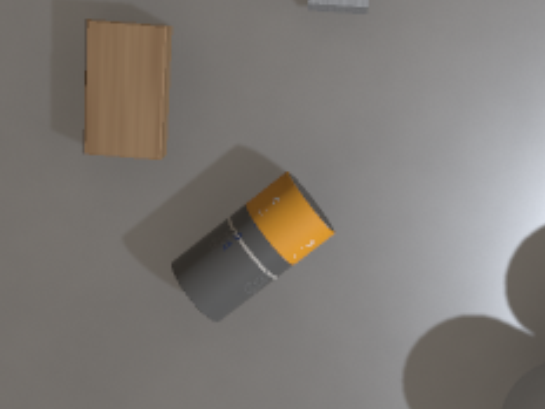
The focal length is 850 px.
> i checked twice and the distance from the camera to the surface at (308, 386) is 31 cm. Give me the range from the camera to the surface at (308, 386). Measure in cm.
31 cm
